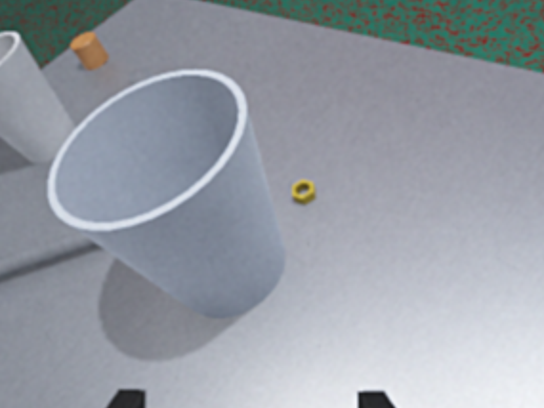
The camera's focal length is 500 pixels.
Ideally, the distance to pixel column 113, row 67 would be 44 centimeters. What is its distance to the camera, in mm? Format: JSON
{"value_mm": 472}
